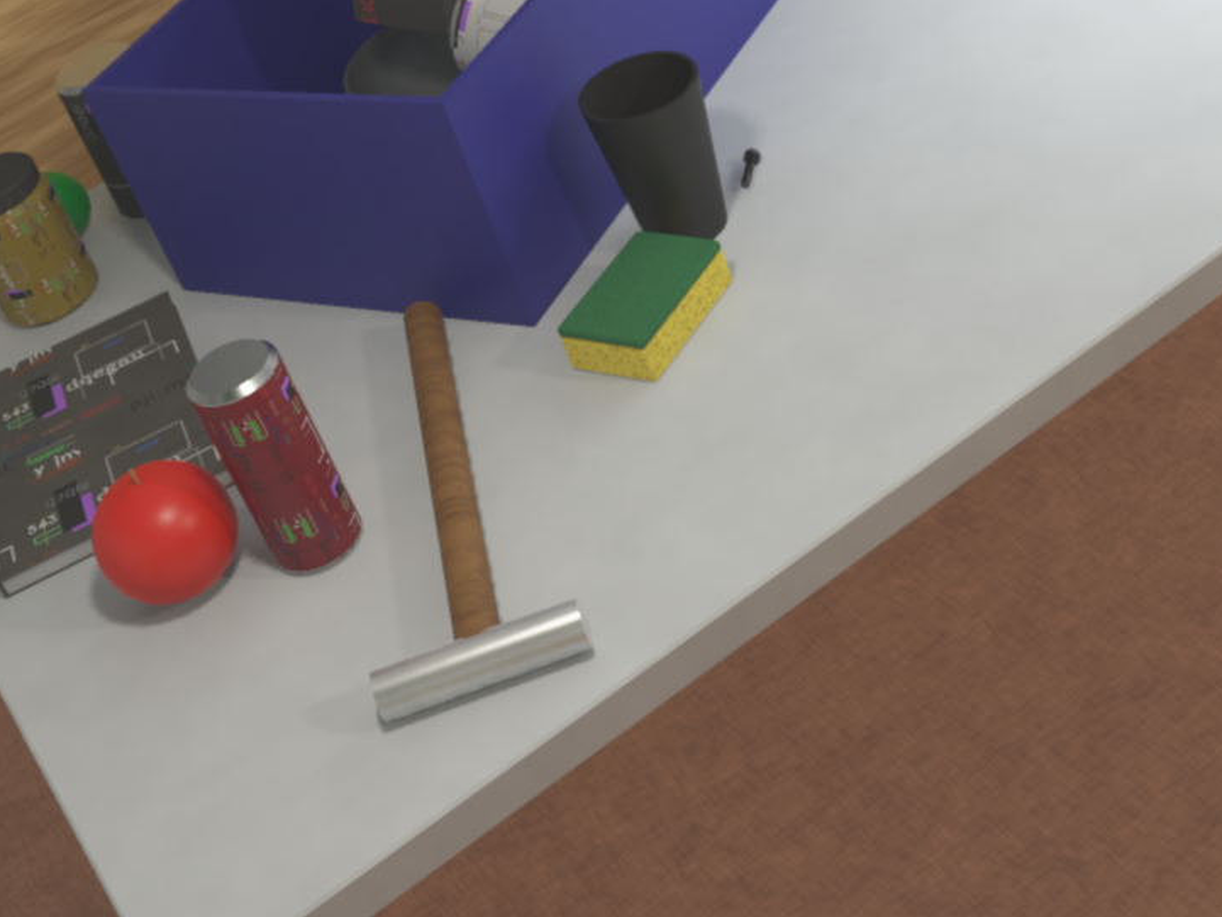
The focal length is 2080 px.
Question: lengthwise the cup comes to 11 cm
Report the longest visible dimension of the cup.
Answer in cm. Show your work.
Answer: Physical size ≈ 11.0 cm (your figure)
Answer: 11.0 cm
